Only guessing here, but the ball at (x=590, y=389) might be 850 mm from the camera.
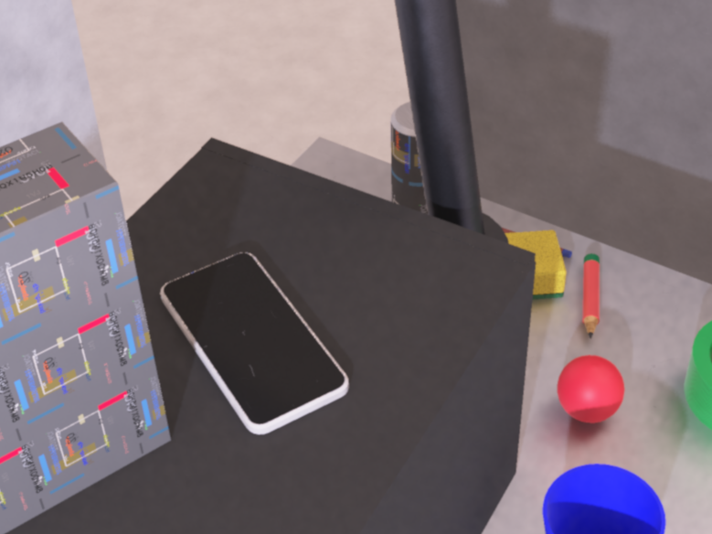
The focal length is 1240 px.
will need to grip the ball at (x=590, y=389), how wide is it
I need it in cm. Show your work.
Distance ≈ 103.5 cm
Edges: (560, 373), (621, 403)
Size in pixels = sqrt((621 - 560)^2 + (403 - 373)^2) = 68 px
Physical size = distance * size in pixels / focal length = 103.5 * 68 / 1240 = 5.7 cm
